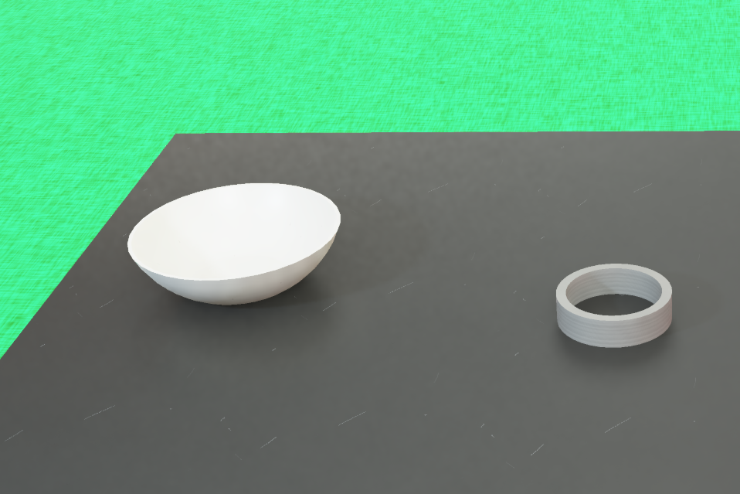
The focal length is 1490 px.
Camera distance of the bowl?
132.4 centimeters.
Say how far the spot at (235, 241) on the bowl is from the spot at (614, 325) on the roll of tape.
37.8 centimeters.
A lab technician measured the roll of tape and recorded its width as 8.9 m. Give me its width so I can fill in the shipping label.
I think there's been a mix-up: it looks like 8.9 centimeters, not 8.9 m.
